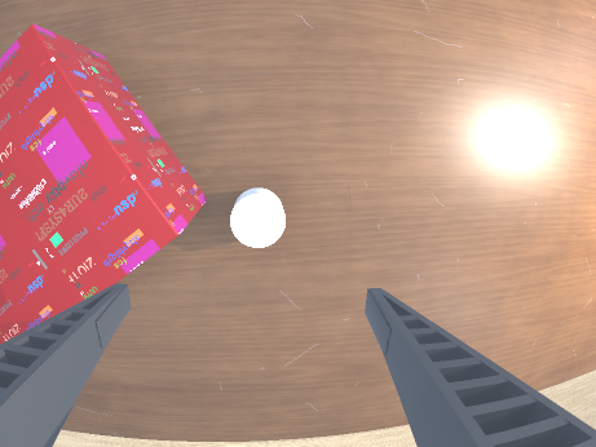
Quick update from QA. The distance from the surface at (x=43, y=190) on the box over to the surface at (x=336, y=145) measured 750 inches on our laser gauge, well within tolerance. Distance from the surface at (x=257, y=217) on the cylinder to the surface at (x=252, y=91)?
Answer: 3.5 inches.
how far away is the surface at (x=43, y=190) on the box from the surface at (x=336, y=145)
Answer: About 7.5 inches, going by the photo. Is 750 inches a typo?
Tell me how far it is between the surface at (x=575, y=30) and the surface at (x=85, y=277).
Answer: 17.3 inches.
